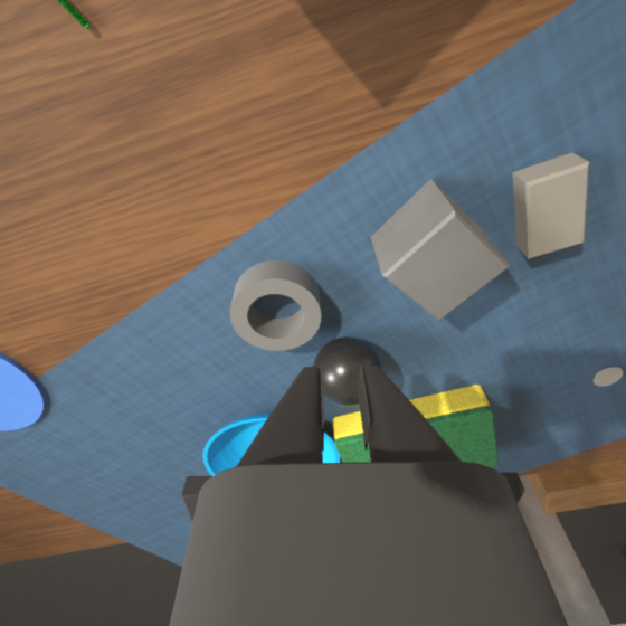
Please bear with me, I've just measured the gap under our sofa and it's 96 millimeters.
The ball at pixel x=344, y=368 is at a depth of 230 millimeters.
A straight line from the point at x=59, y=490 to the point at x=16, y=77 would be 342 millimeters long.
